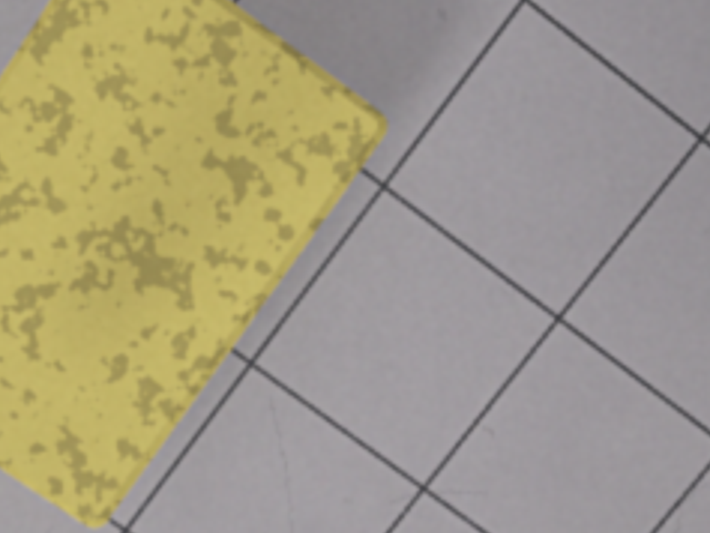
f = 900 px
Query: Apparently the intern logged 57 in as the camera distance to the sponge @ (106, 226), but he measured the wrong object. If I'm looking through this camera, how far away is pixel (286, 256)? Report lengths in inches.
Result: The depth at pixel (286, 256) is 6.4 in.
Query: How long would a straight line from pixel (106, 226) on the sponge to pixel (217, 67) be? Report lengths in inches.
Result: The Euclidean distance from pixel (106, 226) on the sponge to pixel (217, 67) measures 1.4 in.
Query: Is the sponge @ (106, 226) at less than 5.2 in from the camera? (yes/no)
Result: no
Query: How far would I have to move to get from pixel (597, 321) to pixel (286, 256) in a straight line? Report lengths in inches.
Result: The distance from pixel (597, 321) to pixel (286, 256) is 2.9 in.
